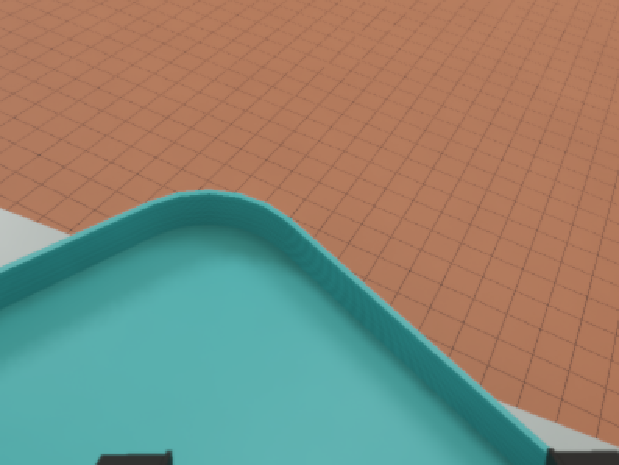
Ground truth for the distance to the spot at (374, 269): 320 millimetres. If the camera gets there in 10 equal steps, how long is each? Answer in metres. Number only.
0.032
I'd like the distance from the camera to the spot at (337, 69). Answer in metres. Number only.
0.455
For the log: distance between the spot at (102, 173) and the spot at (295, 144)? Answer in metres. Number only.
0.116
